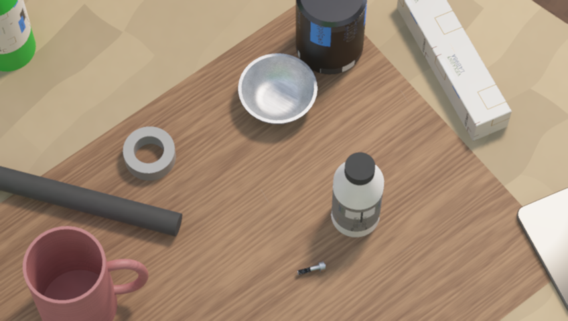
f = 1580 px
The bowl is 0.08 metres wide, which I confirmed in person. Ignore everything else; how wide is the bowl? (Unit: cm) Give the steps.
Real size = 8.0 cm (given)
There's nothing to calculate: the width is 8.0 cm.
